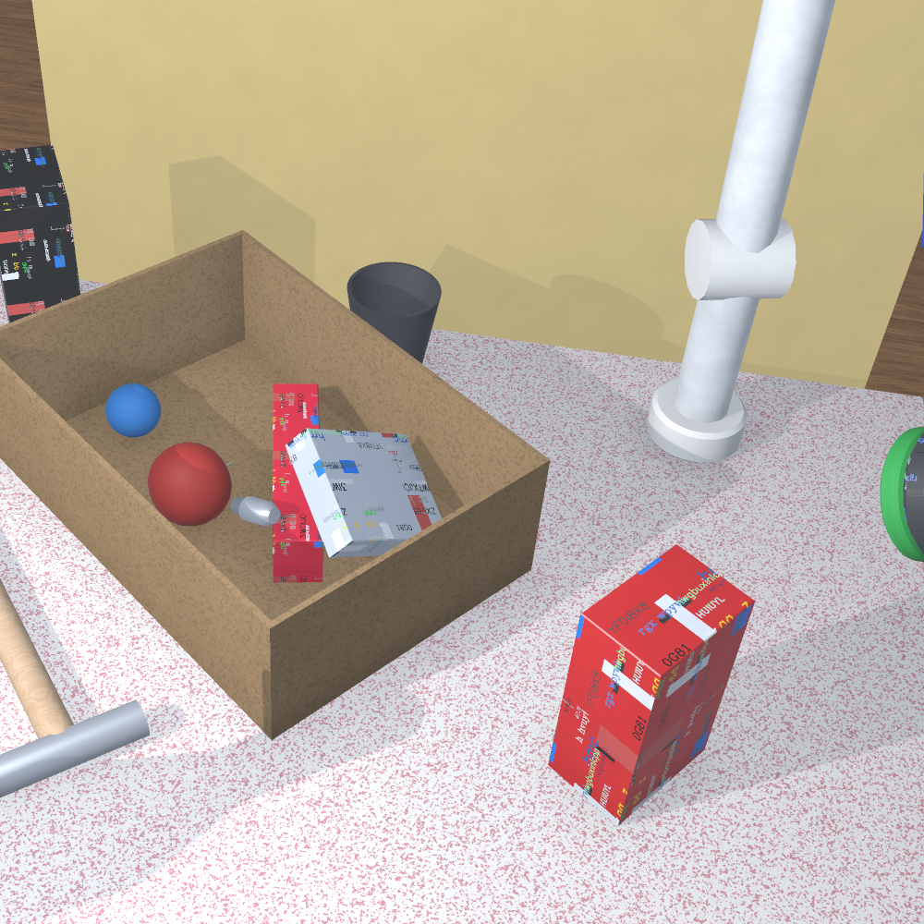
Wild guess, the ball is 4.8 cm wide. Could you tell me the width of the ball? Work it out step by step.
Depth ≈ 115.2 cm
Opposite edges: (114, 391), (152, 429)
Size in the image = √((152 − 114)² + (429 − 391)²) = 54 px
Focal length ≈ 1370 px
Real size = depth × size in the image ÷ focal length = 115.2 × 54 ÷ 1370 = 4.5 cm
